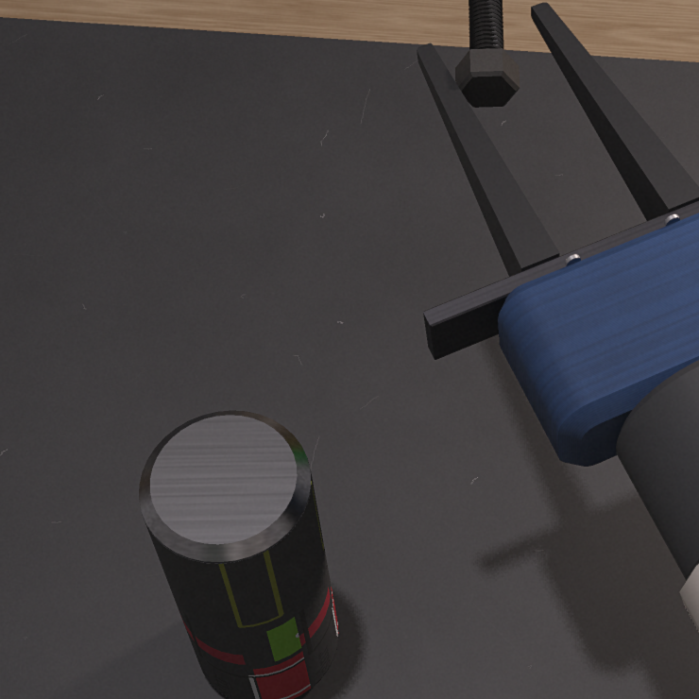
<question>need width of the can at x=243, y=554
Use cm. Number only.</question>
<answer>5.1</answer>
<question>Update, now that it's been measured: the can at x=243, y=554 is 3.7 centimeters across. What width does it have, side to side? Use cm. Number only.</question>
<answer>3.7</answer>
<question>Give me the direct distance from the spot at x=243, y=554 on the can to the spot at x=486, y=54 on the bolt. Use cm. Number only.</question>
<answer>13.2</answer>
